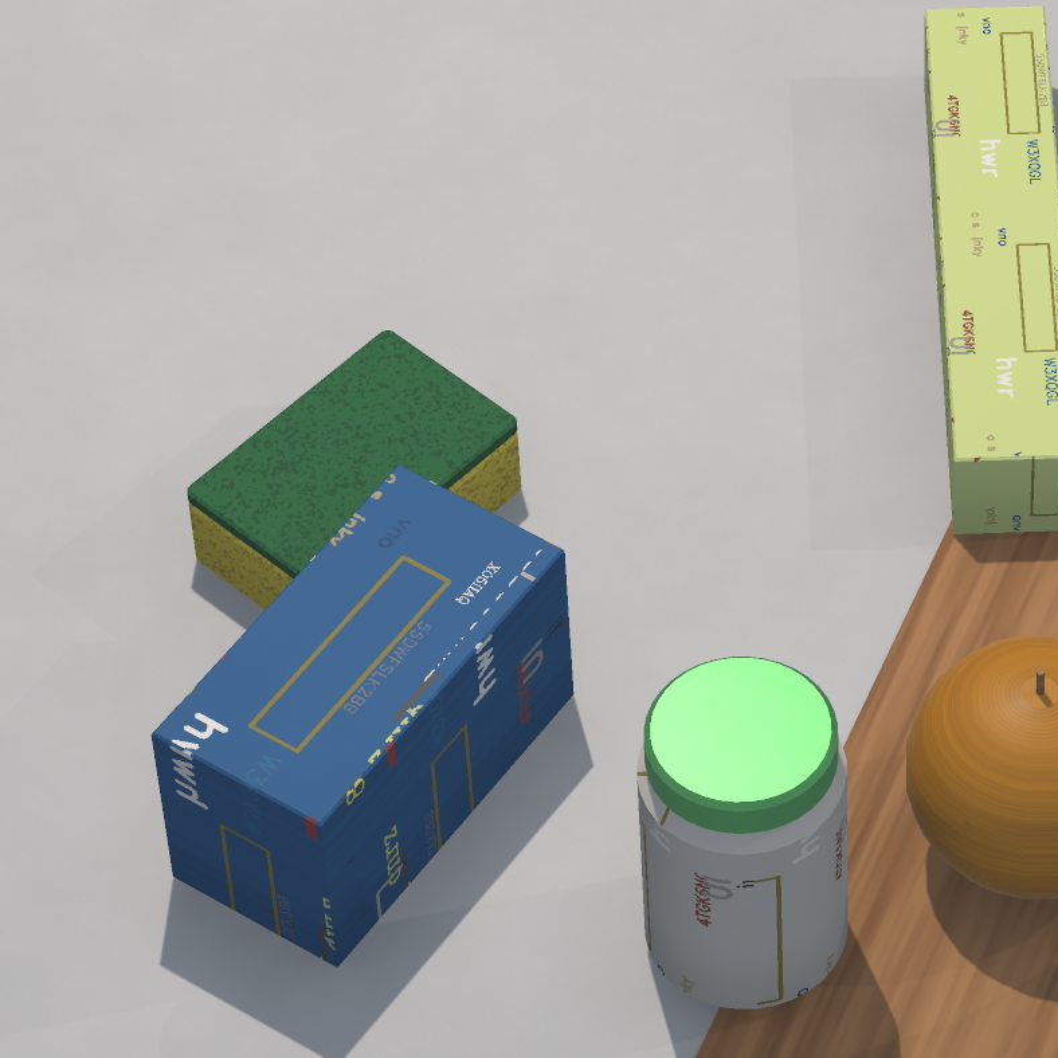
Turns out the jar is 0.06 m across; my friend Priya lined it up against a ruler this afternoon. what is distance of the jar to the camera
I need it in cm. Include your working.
Real size ≈ 6.0 cm, as given
Edges: (641, 833), (847, 832)
Size in pixels = √((847 - 641)² + (833 - 832)²) = 206 px
Focal length ≈ 6010 px
Distance from the camera = focal length × real size / size in pixels = 6010 × 6.0 / 206 = 175.0 cm
